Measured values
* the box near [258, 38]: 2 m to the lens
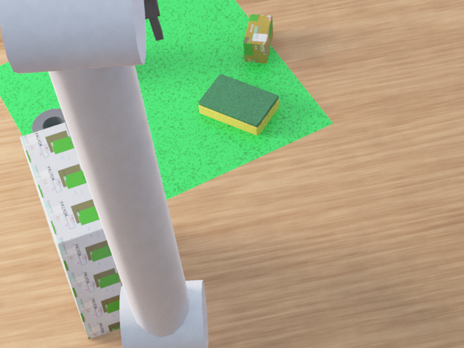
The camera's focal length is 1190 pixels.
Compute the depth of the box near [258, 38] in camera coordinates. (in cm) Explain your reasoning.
Depth = 200.0 cm (from the question)
There's nothing to calculate: the depth is 200.0 cm.
